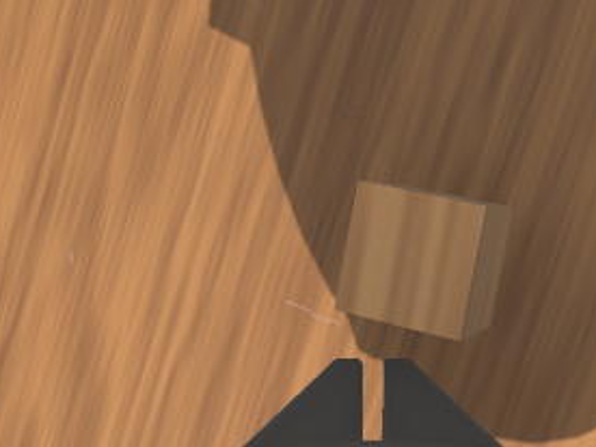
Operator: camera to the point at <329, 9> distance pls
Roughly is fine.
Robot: 15 centimeters.
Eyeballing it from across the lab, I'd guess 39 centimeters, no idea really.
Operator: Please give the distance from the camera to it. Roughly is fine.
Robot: 15 centimeters.
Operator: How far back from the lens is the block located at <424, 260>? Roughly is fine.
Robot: 13 centimeters.
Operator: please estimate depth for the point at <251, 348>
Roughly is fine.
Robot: 16 centimeters.
